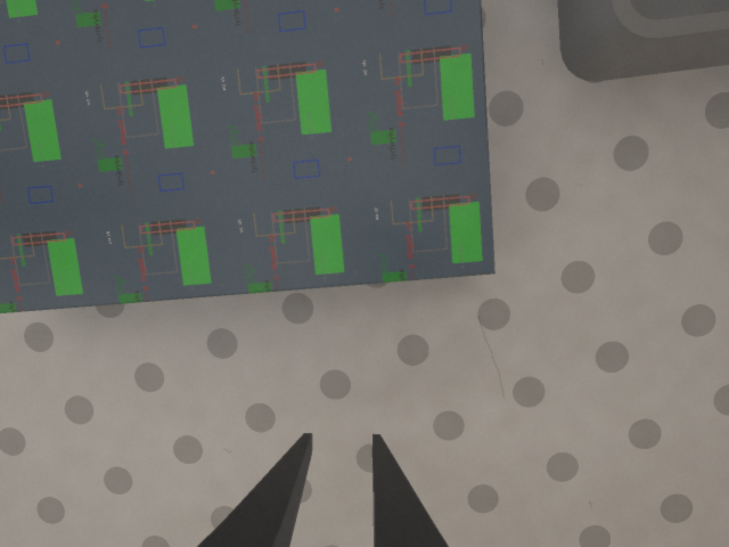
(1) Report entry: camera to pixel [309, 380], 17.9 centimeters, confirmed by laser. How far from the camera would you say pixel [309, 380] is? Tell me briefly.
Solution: Using the given value, 17.9 centimeters.
